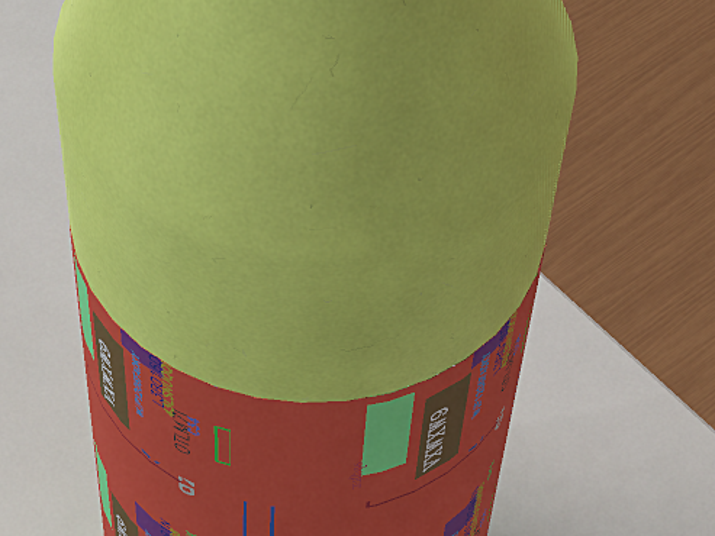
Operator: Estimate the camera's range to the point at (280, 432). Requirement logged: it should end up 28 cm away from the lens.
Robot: About 31 cm
